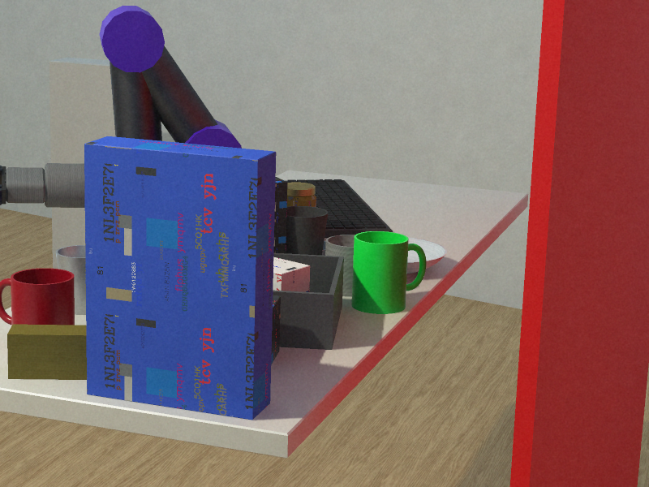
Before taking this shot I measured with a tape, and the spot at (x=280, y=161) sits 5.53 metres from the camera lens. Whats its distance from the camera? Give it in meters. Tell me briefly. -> The range from the camera to the spot at (x=280, y=161) is 5.53 metres.
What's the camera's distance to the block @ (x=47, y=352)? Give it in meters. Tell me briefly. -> The distance between the lens and the block @ (x=47, y=352) is 1.65 metres.
